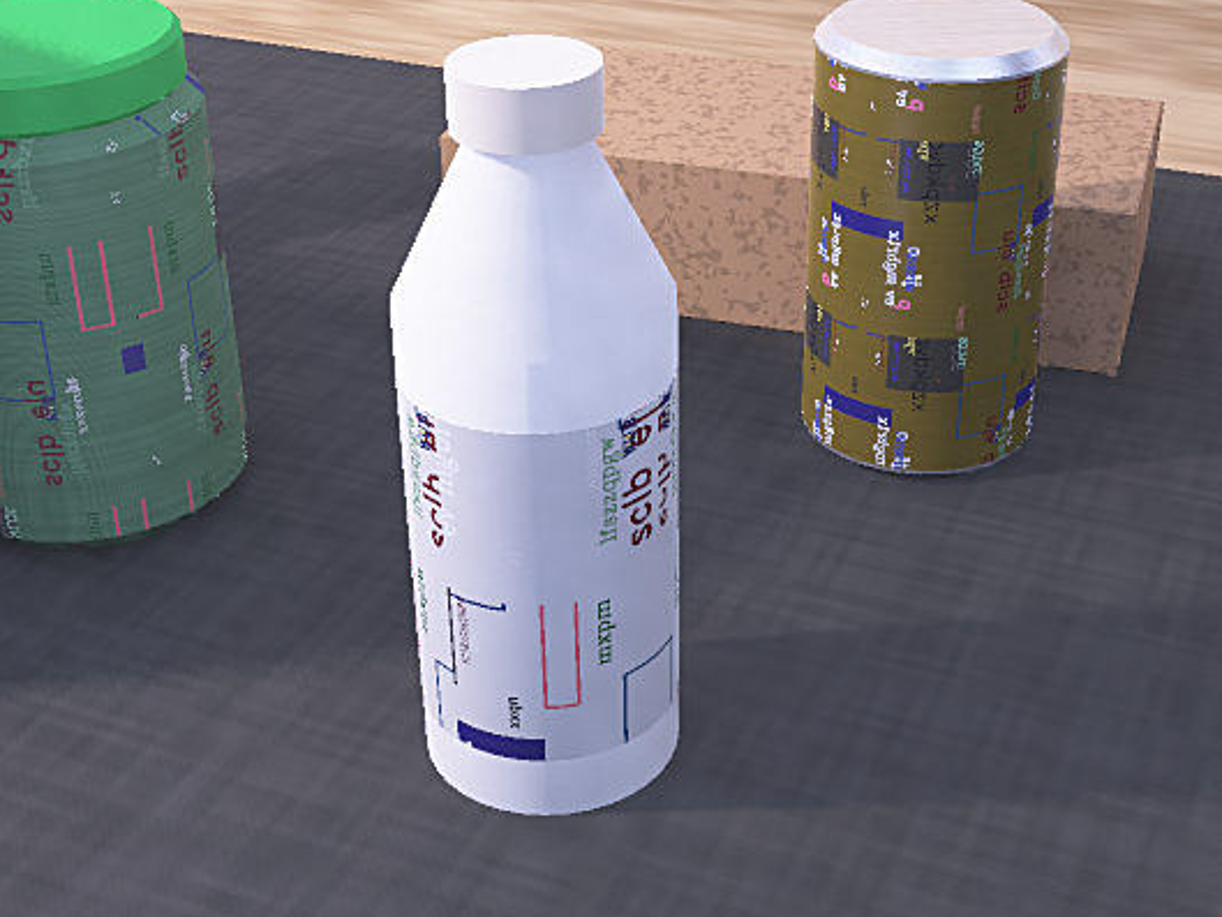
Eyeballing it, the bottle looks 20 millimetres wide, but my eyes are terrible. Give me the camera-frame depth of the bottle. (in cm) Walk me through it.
True size ≈ 5.6 cm
Edges: (401, 429), (678, 420)
Apparent size = sqrt((678 - 401)^2 + (429 - 420)^2) = 277 px
Focal length ≈ 1900 px
Depth = focal length * true size / apparent size = 1900 * 5.6 / 277 = 38.4 cm
